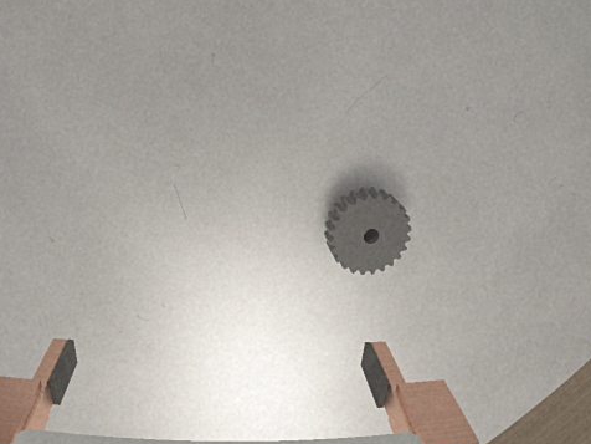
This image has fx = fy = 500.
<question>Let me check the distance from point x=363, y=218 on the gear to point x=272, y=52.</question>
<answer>0.103 m.</answer>
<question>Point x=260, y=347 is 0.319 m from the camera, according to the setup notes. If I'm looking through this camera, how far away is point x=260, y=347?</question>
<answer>0.319 m.</answer>
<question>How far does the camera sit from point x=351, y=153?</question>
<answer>0.279 m.</answer>
